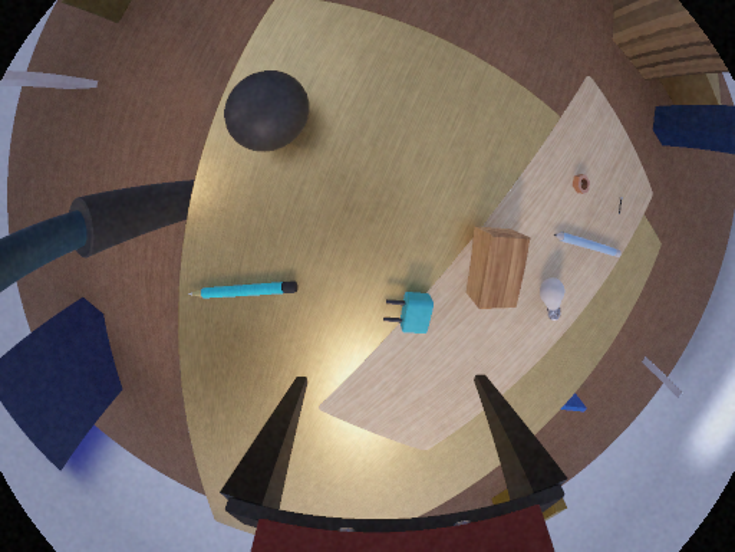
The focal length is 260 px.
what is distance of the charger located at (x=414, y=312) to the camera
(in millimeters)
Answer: About 231mm.
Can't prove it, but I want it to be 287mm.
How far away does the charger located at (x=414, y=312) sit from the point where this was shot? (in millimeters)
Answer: About 231mm from the camera.
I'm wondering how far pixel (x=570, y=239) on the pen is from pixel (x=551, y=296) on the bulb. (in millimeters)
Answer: approx 67mm
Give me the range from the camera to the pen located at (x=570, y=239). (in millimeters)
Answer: It's 219mm away.
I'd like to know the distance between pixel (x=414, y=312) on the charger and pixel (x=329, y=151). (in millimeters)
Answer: Around 161mm.
